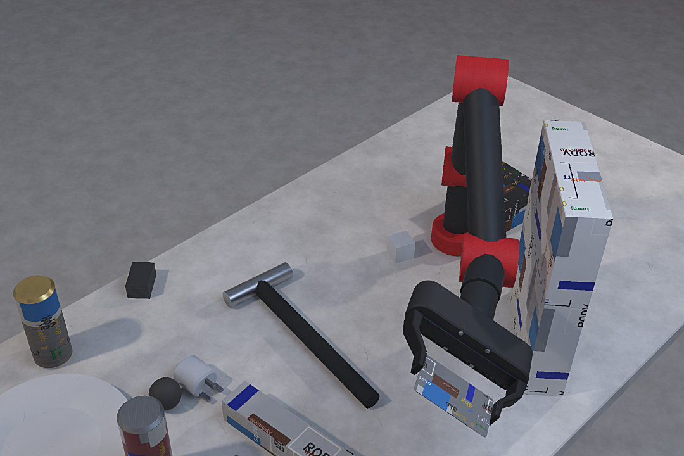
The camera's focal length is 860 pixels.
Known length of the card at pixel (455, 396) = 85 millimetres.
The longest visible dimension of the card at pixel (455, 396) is 85 millimetres.
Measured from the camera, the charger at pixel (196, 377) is 1130 millimetres away.
